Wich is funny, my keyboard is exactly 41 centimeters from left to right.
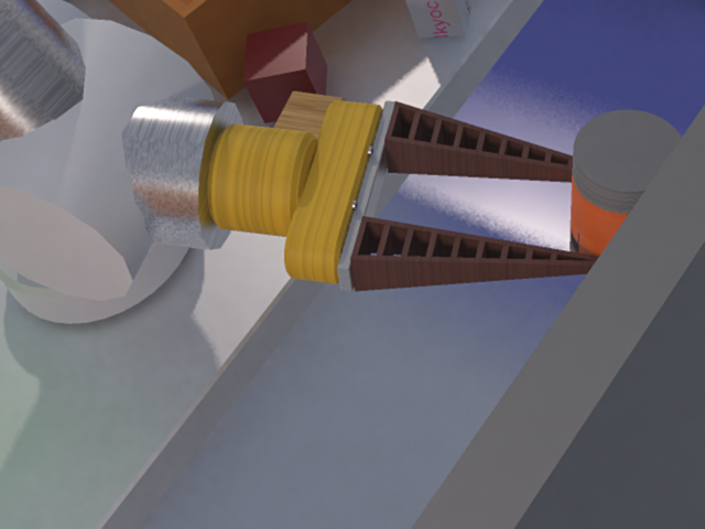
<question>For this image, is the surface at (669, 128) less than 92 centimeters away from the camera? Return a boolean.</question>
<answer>True</answer>
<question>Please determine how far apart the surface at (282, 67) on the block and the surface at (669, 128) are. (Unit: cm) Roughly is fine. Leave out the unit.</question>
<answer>30</answer>
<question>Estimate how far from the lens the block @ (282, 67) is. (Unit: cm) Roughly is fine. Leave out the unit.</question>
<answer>89</answer>
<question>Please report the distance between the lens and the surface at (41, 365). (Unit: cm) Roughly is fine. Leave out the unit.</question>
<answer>86</answer>
